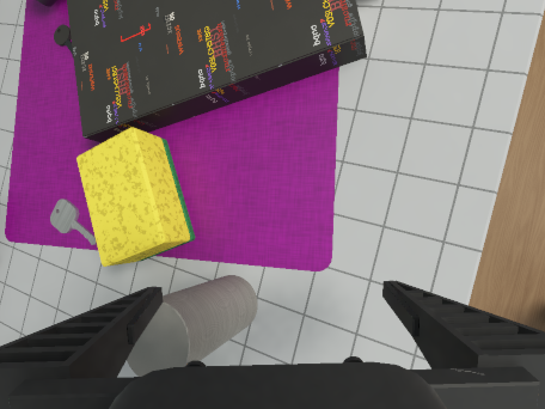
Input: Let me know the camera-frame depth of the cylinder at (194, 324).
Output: Close to 16.7cm.
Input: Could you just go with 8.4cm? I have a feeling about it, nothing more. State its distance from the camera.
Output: Maybe 16.7cm.
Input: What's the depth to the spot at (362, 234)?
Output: About 22.1cm.
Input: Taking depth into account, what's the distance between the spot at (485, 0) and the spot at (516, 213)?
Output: It comes to 70.1cm.
